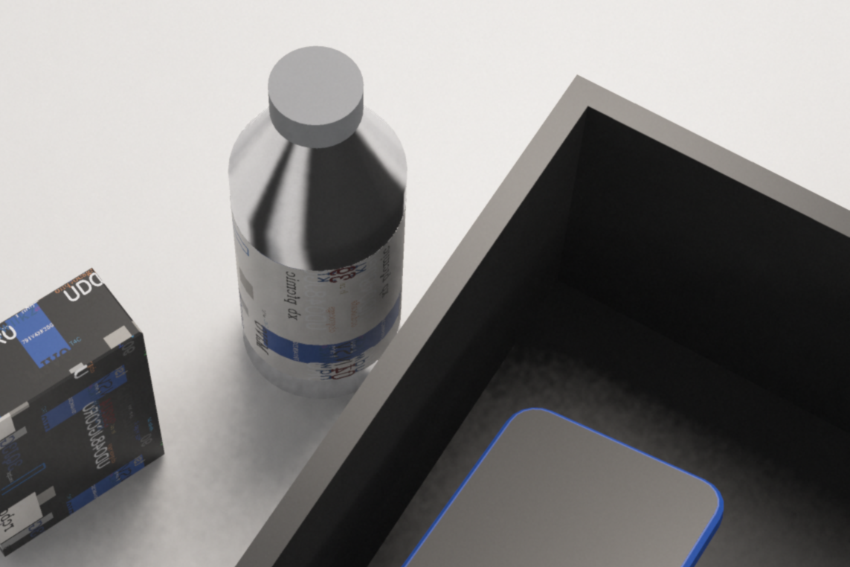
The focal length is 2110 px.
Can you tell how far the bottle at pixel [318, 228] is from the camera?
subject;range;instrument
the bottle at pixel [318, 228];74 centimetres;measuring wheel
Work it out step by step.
Depth ~ 74.0 cm, as given
So the depth is 74.0 cm.
